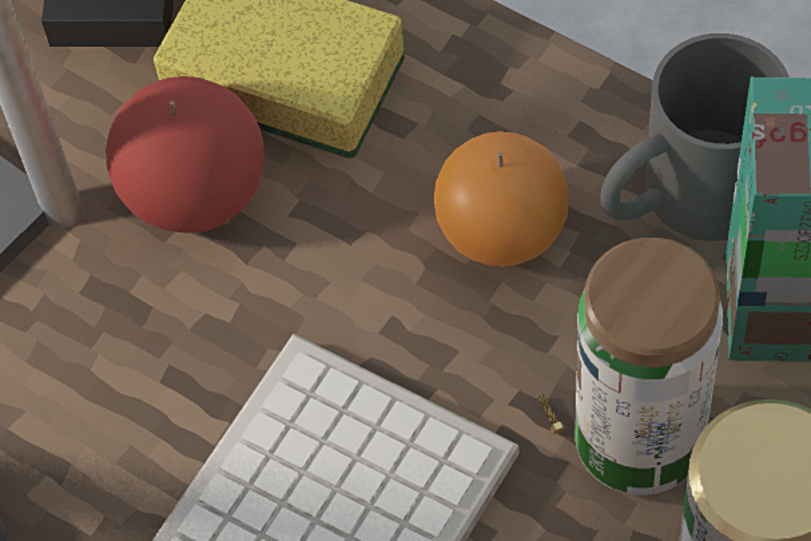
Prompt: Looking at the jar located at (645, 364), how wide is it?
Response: 6.2 cm

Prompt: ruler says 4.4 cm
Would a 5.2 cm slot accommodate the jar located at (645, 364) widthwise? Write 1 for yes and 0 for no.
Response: 1

